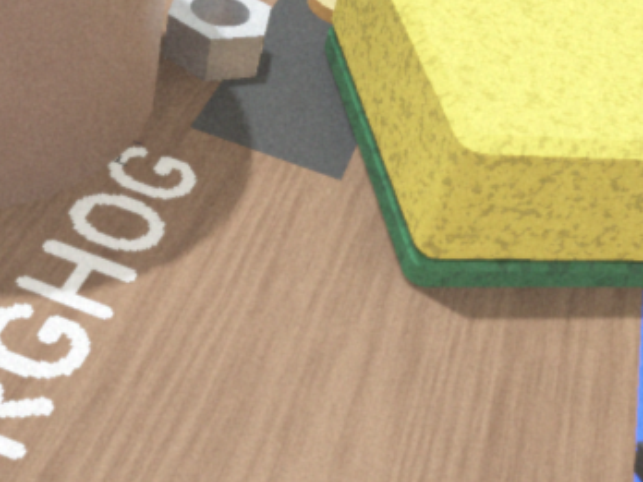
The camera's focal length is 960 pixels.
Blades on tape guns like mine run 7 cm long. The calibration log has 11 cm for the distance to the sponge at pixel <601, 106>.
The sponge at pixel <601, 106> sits 11 cm from the camera.
